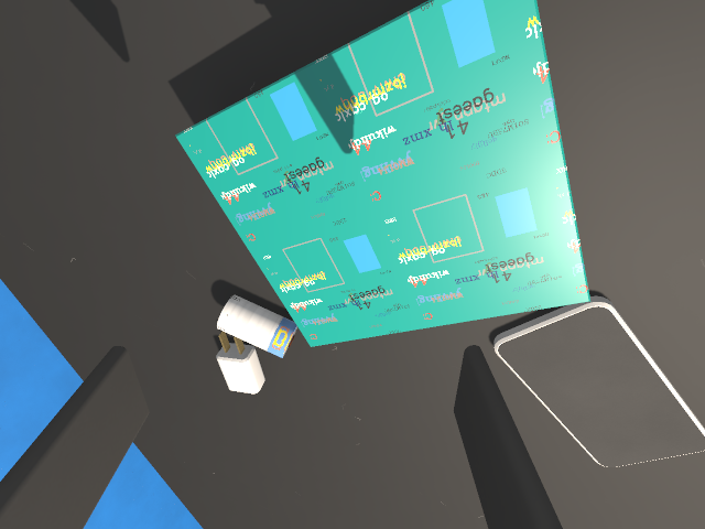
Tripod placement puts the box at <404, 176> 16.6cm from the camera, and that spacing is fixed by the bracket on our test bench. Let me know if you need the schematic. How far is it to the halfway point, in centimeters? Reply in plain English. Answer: That would be 8.3cm.
